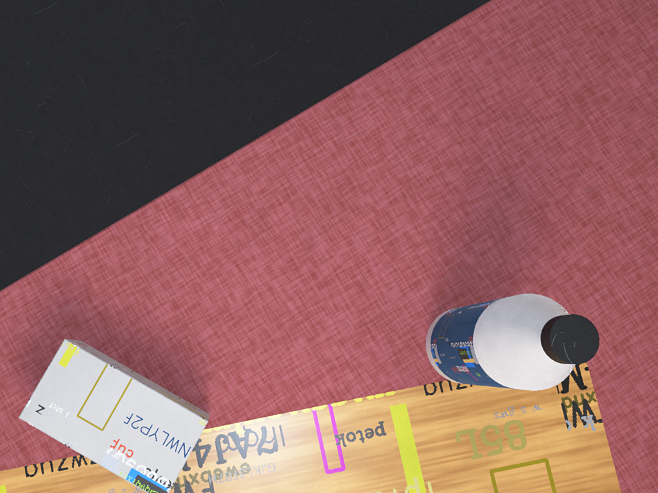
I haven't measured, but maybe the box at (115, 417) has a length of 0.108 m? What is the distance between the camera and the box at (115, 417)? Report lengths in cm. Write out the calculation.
Real size: about 12.7 cm
Edges: (43, 375), (187, 458)
Size in pixels = sqrt((187 - 43)^2 + (458 - 375)^2) = 166 px
Focal length: about 750 px
Depth = focal length * real size / size in pixels = 750 * 12.7 / 166 = 57.4 cm
